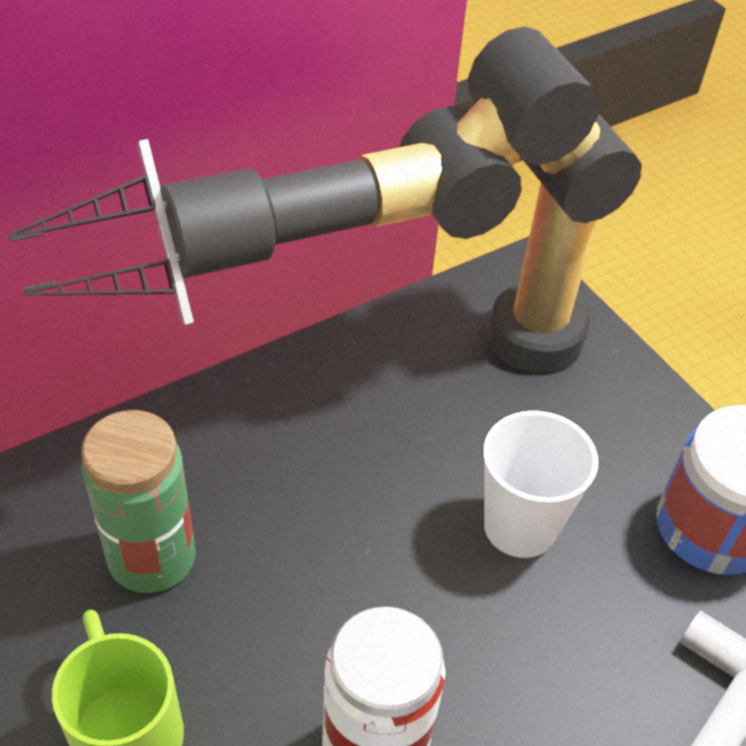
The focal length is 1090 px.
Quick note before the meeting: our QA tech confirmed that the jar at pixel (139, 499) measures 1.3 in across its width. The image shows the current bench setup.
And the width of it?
1.3 in
